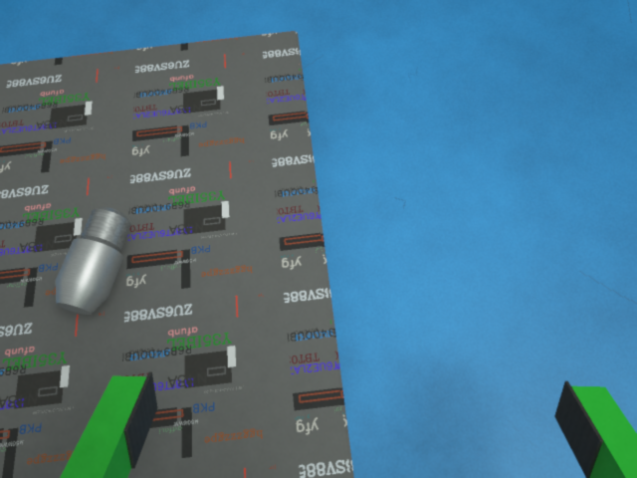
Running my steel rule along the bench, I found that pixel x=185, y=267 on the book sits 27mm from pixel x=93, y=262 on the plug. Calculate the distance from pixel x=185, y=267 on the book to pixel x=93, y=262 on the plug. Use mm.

27mm

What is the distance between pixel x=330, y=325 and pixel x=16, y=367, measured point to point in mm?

93mm

